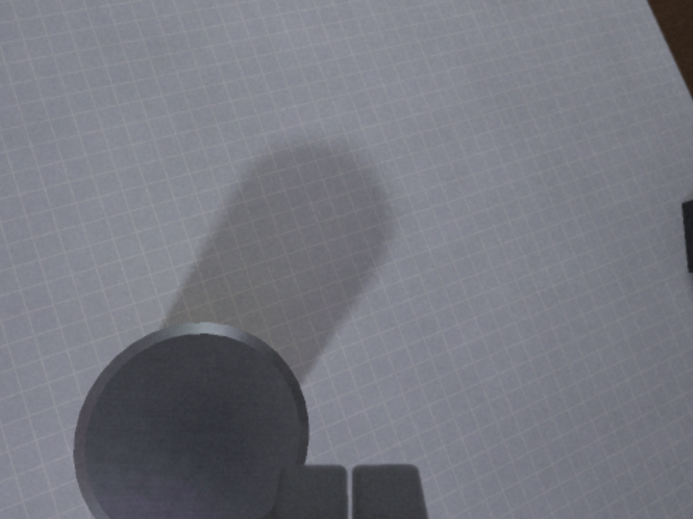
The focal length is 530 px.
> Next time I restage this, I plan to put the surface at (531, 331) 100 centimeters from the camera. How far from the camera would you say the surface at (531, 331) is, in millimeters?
330 mm.
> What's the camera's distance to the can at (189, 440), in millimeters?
166 mm.
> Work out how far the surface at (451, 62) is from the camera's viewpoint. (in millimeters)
353 mm.
